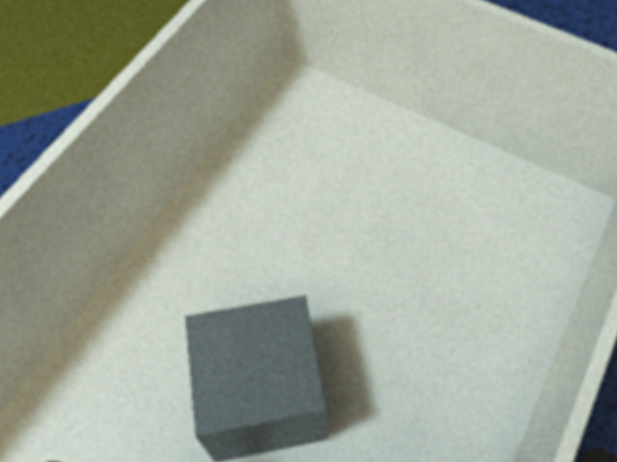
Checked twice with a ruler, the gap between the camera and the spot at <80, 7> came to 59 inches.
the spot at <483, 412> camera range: 11 inches
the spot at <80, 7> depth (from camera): 59 inches
